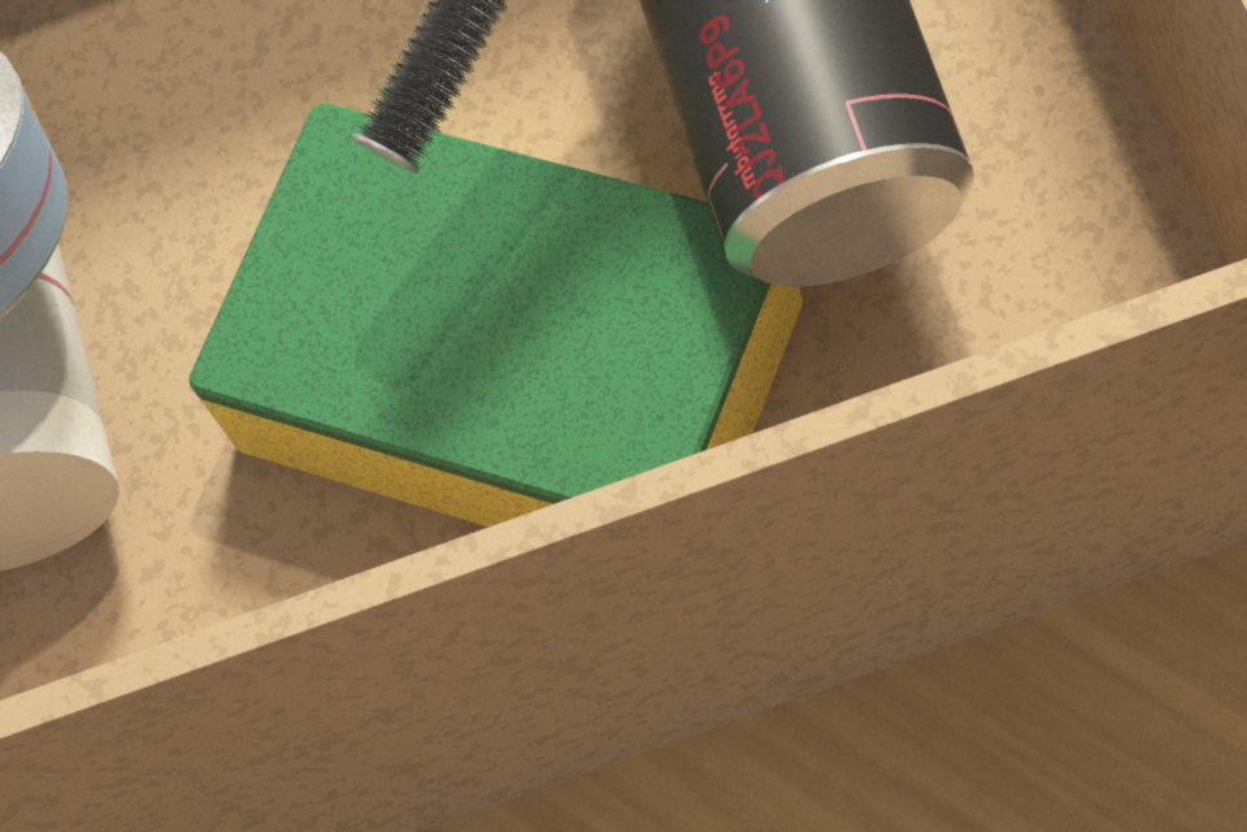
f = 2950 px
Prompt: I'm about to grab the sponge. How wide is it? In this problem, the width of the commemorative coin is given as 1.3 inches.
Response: 3.1 inches

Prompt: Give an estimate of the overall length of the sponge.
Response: 4.6 inches

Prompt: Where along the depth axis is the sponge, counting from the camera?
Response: 24.7 inches

